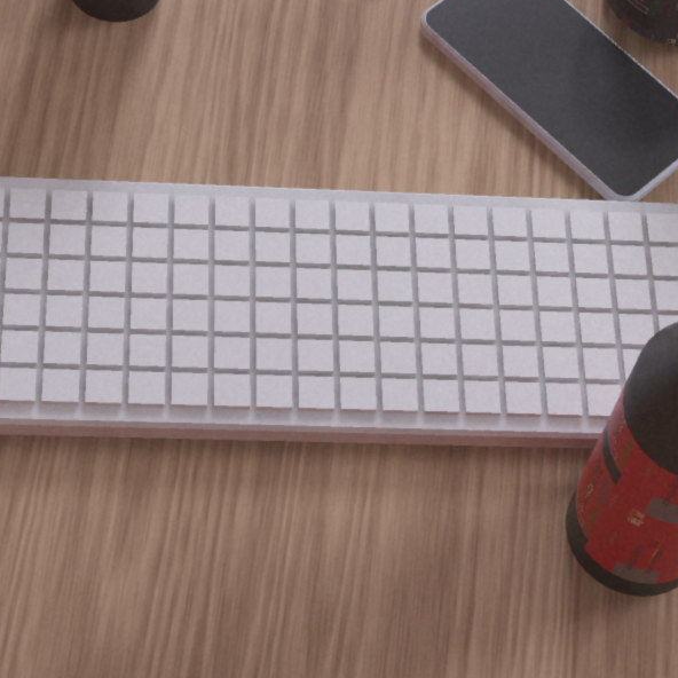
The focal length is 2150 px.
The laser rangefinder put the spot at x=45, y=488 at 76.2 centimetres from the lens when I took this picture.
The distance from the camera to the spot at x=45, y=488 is 76.2 centimetres.
